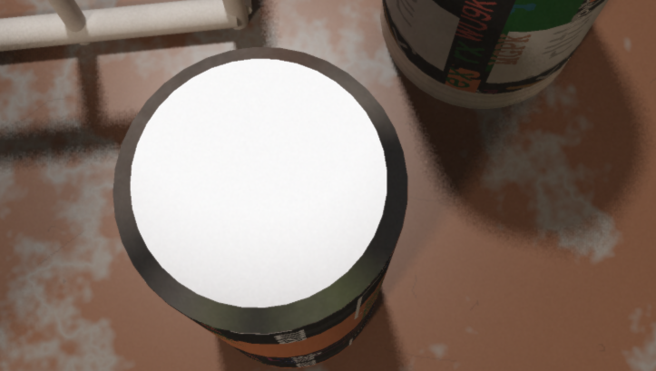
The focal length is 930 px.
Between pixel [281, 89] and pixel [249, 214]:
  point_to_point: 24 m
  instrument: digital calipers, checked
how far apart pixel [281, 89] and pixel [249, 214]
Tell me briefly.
About 24 millimetres, going by the photo. Is 24 m a typo?
